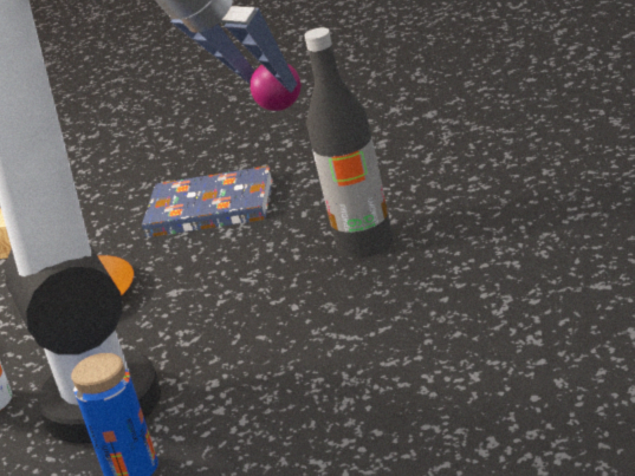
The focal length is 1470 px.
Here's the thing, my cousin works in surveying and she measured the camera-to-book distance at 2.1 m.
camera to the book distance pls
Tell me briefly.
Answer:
The book has a depth from the camera of 2.1 m.
